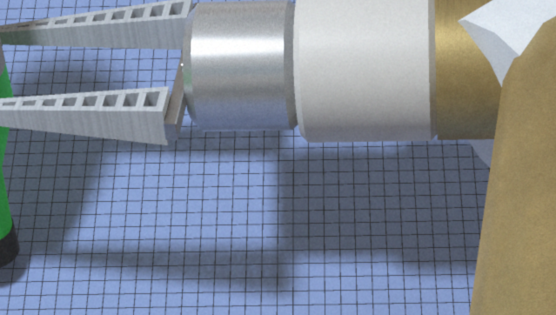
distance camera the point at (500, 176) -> 495 millimetres
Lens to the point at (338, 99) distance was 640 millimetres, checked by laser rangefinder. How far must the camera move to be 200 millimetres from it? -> 440 millimetres
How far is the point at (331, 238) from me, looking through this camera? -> 775 millimetres
